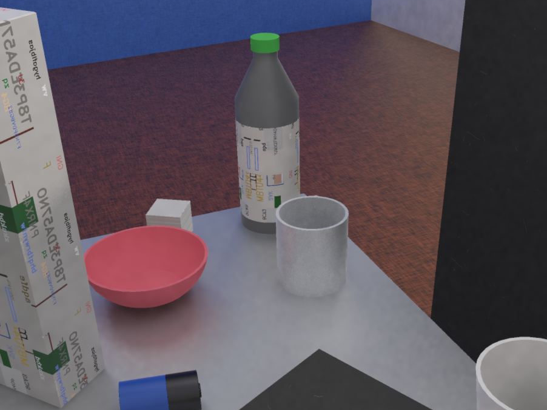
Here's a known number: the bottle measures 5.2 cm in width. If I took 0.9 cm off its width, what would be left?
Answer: 4.3 cm
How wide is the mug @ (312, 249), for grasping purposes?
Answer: about 5.3 cm
